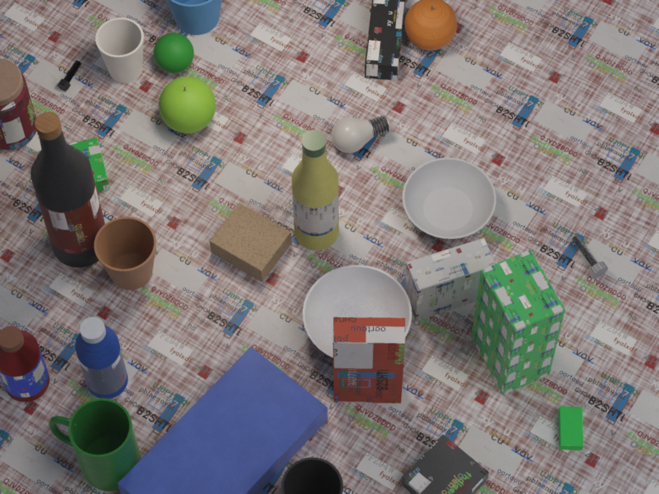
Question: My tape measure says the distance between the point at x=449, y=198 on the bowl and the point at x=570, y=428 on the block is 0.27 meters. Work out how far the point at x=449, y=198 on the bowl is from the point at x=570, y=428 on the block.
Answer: 0.27 meters

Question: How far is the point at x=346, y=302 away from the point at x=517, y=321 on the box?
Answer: ~0.22 meters

